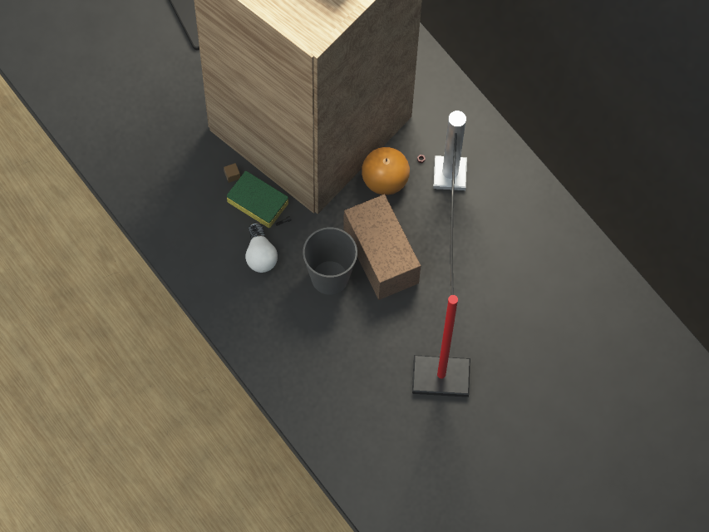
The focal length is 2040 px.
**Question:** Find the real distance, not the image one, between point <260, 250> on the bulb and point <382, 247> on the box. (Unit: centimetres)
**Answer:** Approximately 21 cm.

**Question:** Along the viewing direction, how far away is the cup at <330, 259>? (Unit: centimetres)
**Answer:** Approximately 353 cm.

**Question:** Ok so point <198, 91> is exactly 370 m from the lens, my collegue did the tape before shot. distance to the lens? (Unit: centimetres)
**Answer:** Roughly 367 cm. The 370 m figure must have the wrong number or unit.

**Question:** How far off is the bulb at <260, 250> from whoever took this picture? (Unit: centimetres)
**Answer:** Approximately 349 cm.

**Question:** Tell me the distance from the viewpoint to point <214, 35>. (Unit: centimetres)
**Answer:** Approximately 328 cm.

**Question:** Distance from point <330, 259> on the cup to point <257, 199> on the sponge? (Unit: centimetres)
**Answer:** Approximately 17 cm.

